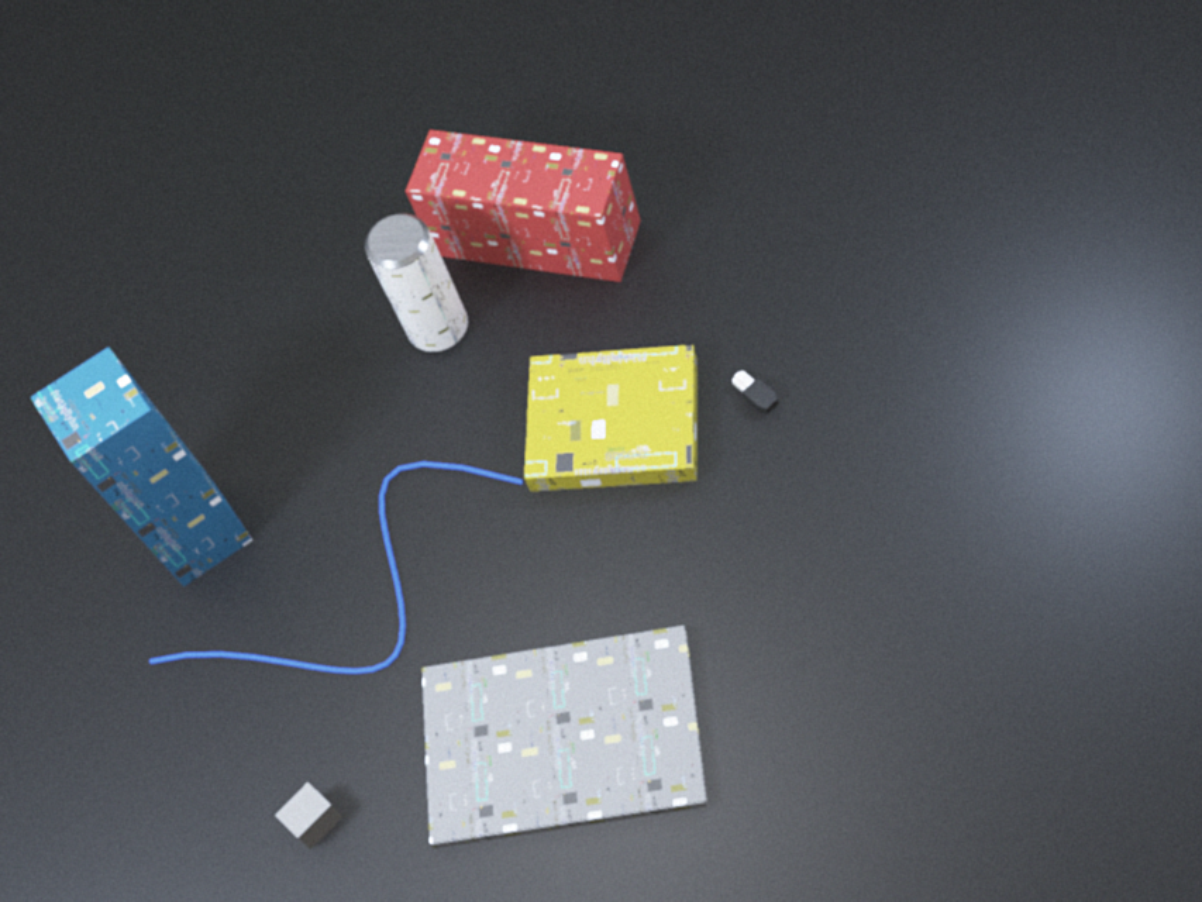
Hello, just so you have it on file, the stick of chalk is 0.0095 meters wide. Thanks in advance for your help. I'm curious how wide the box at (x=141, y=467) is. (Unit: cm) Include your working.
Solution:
Depth: about 136.9 cm
Endpoints: (104, 497), (180, 438)
Size in the image = sqrt((180 - 104)^2 + (497 - 438)^2) = 96 px
Focal length: about 1850 px
Actual size = depth * size in the image / focal length = 136.9 * 96 / 1850 = 7.1 cm
